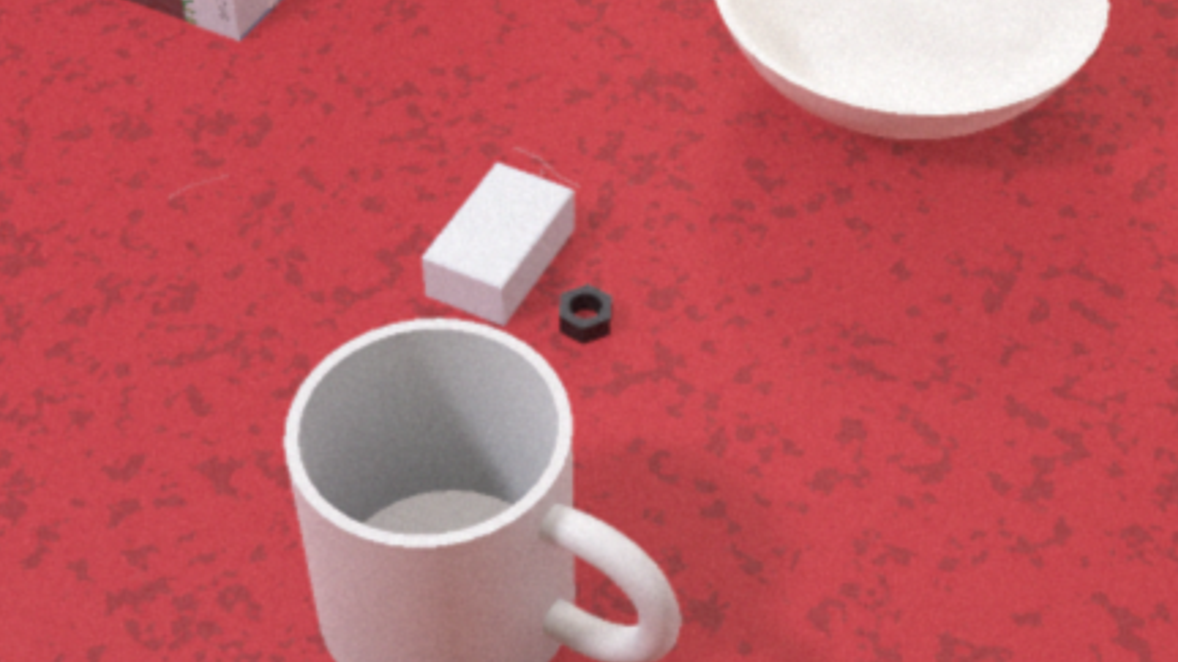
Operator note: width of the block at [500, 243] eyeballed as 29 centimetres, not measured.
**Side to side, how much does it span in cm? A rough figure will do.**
3 centimetres

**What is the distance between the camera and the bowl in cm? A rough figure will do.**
69 centimetres

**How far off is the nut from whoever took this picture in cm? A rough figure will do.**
59 centimetres

